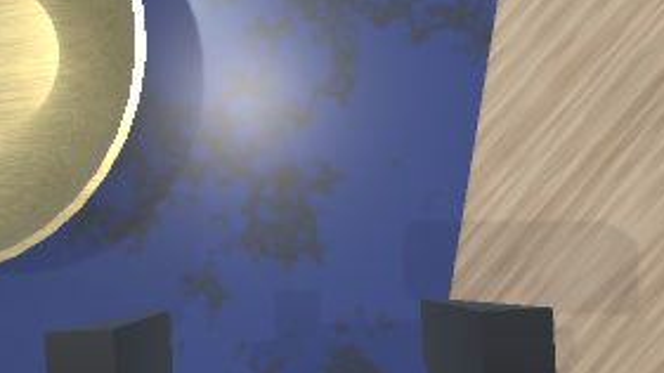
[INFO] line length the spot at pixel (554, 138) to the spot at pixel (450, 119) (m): 0.039
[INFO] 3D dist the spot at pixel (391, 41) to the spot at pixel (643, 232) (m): 0.116
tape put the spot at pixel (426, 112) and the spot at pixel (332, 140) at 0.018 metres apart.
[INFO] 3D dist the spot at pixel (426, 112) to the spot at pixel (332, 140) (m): 0.018
